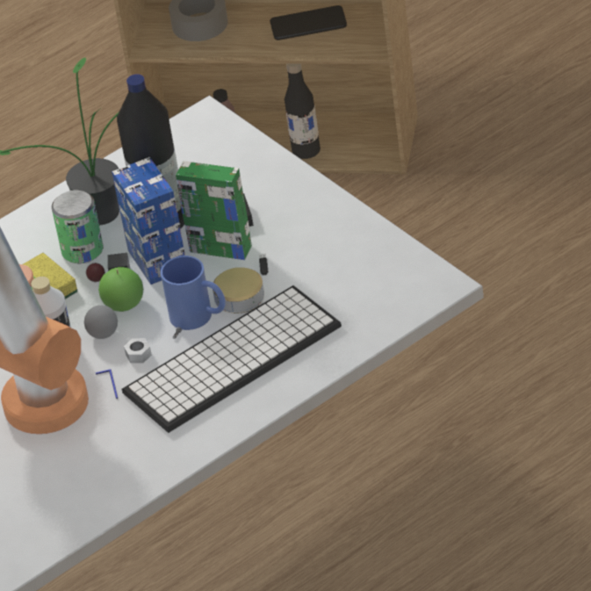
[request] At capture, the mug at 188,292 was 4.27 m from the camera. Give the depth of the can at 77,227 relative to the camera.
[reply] Approximately 4.4 m
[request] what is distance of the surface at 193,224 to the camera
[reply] Approximately 4.4 m
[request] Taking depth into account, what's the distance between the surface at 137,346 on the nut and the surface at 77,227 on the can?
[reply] Approximately 0.22 m
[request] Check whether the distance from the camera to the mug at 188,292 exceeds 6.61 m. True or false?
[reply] False
